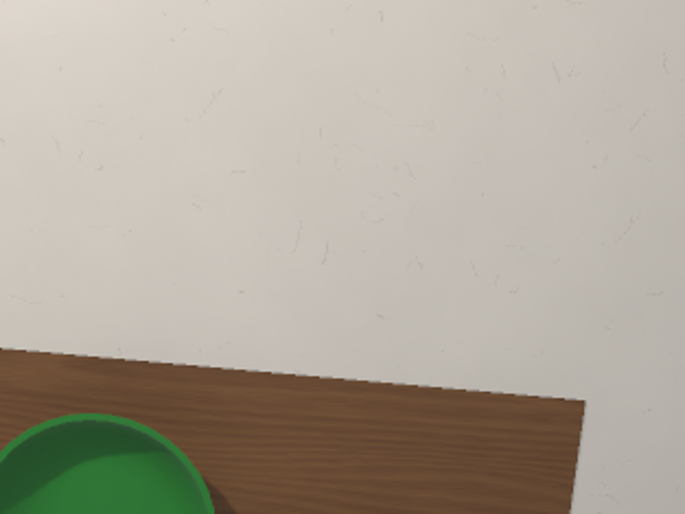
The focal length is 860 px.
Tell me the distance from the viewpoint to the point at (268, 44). ~14.5 inches
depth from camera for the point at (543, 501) ~15.5 inches
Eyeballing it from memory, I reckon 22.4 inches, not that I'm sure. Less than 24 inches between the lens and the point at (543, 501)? yes
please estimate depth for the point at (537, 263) ~15.1 inches
